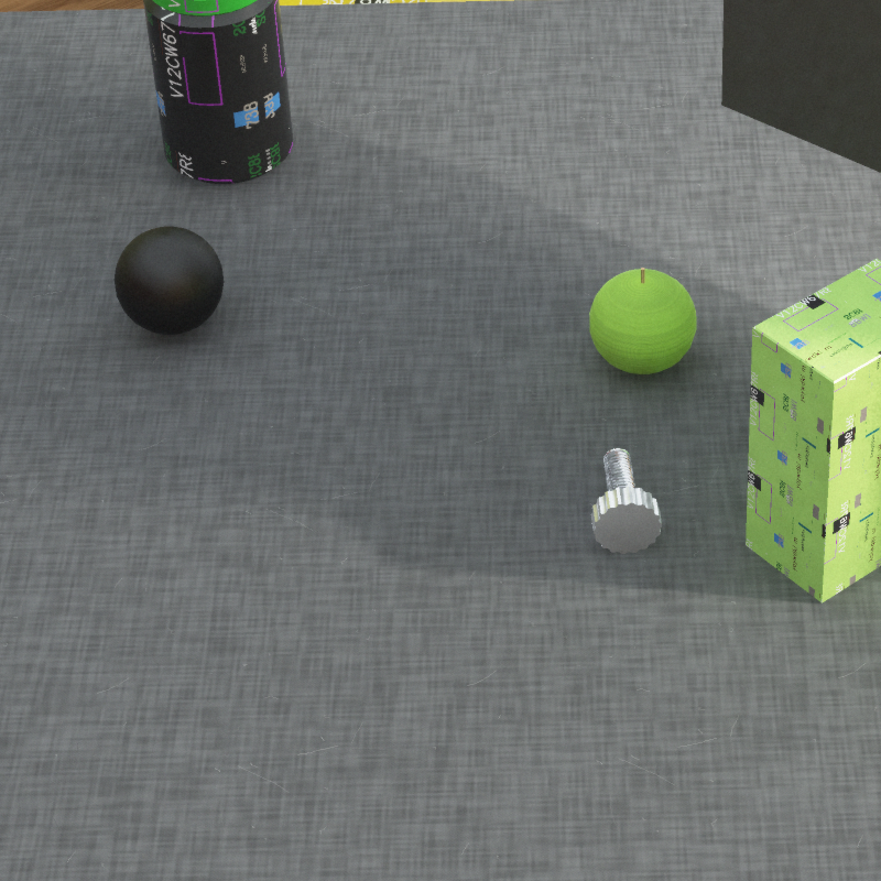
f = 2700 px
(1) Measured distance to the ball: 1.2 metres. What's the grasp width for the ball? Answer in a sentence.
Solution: Width-wise, the ball comes in at 0.05 metres.
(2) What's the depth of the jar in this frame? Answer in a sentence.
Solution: The scene depth at the jar is 1.27 metres.
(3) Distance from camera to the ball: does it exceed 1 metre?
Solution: yes
